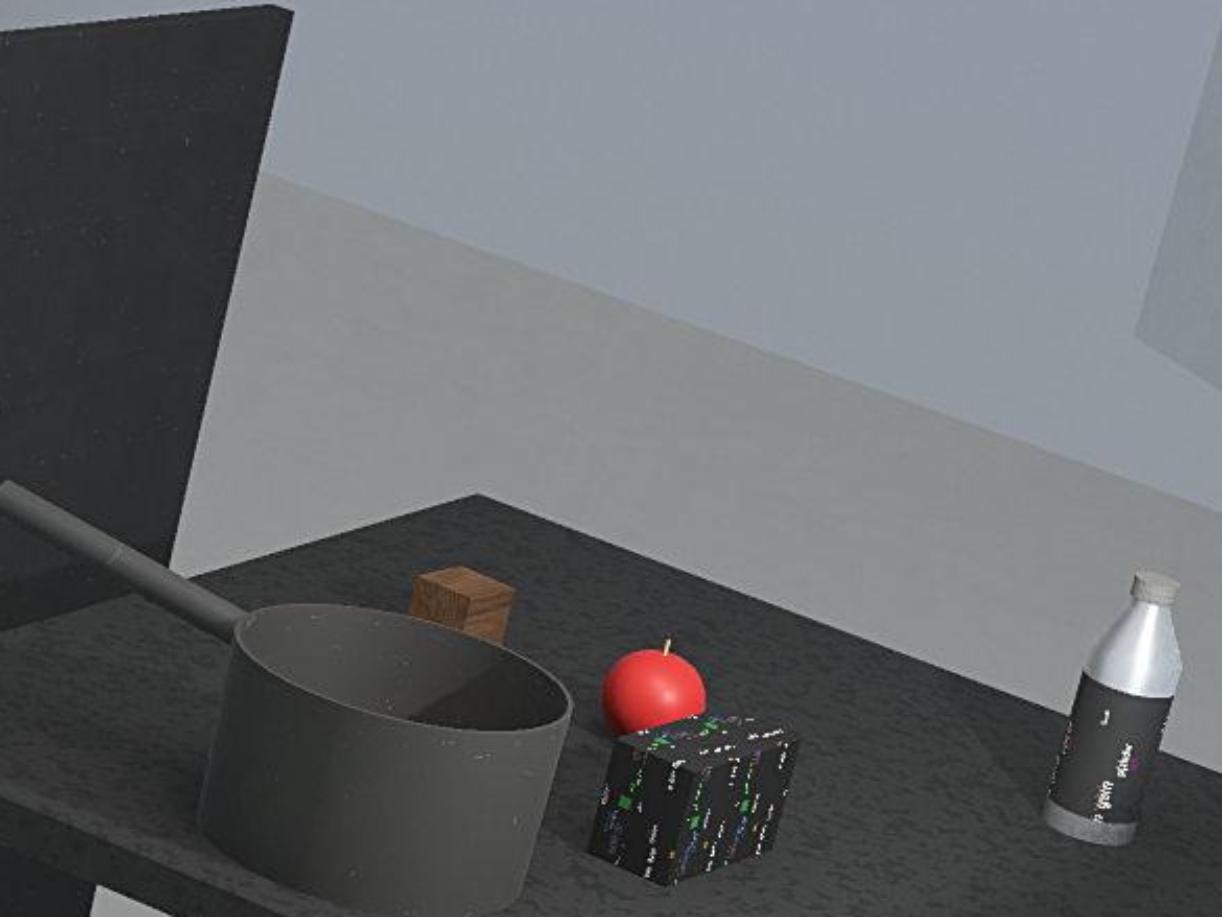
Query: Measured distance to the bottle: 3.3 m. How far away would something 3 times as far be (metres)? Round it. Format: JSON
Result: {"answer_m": 9.9}
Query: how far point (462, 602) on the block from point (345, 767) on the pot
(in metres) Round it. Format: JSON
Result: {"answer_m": 0.5}
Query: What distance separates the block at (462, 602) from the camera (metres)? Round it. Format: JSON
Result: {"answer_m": 3.4}
